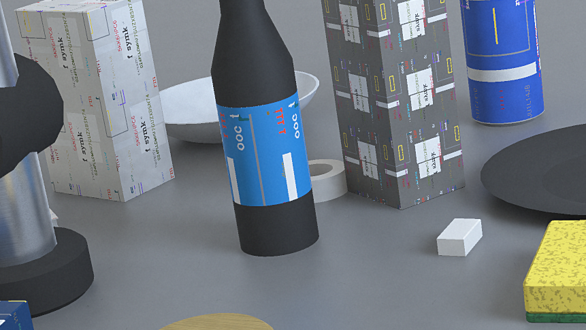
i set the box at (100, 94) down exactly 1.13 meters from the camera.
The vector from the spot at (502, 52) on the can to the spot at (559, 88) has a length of 0.14 meters.
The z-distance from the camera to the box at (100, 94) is 1.13 meters.
